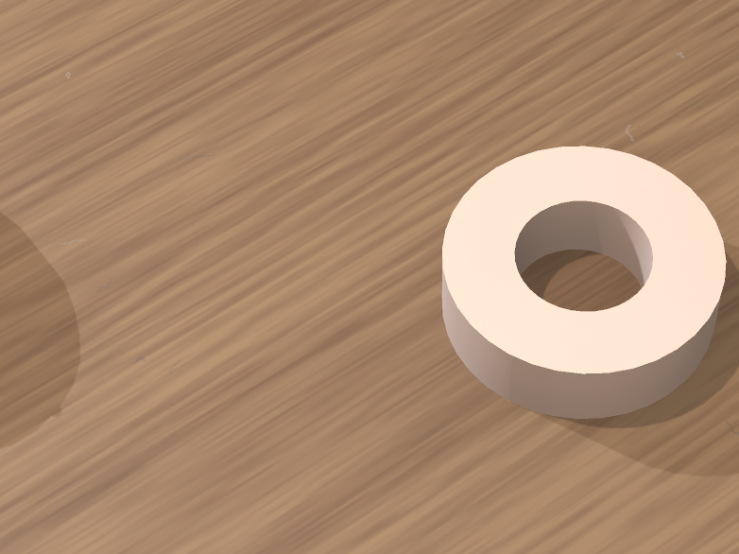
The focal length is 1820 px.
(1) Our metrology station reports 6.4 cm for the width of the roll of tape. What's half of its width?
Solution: That comes to 3.2 cm.
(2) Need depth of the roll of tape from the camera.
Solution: 40.5 cm from the camera.
